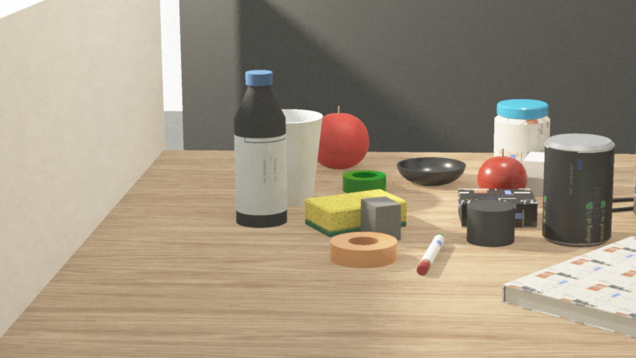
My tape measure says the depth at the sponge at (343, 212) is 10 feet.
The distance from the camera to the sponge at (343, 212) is 10 feet.
